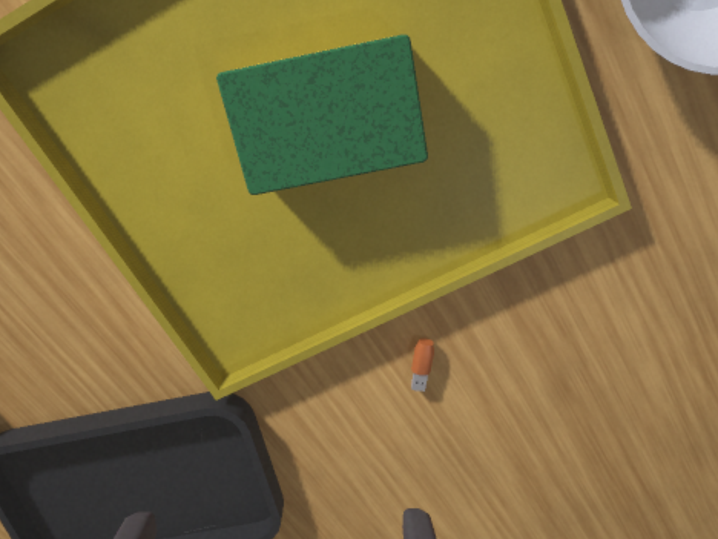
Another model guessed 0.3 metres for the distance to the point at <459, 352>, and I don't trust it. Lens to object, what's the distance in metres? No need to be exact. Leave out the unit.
0.33
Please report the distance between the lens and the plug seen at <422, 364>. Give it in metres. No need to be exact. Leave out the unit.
0.33
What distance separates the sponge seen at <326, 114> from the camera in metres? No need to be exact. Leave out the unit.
0.25
